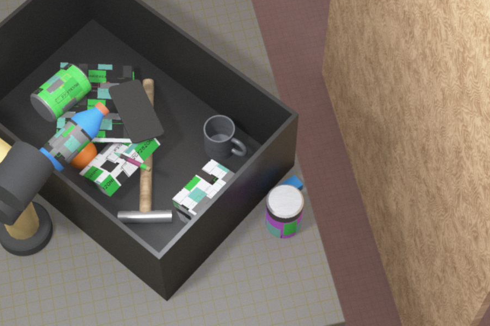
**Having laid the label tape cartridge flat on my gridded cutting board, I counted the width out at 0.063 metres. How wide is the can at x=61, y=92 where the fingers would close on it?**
0.07 metres.

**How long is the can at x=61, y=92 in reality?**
0.12 metres.

